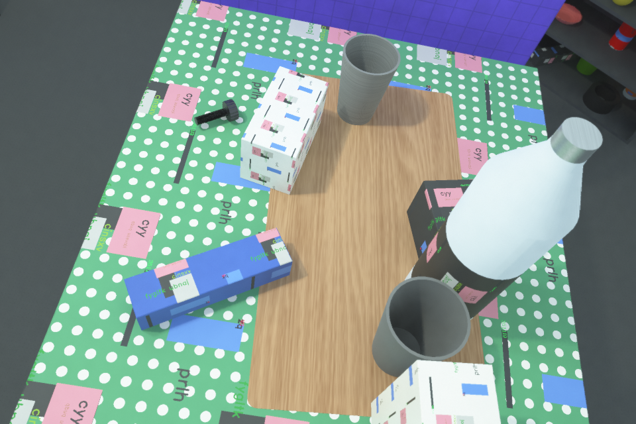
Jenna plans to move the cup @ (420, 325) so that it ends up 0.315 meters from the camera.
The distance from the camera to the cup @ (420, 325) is 0.587 meters.
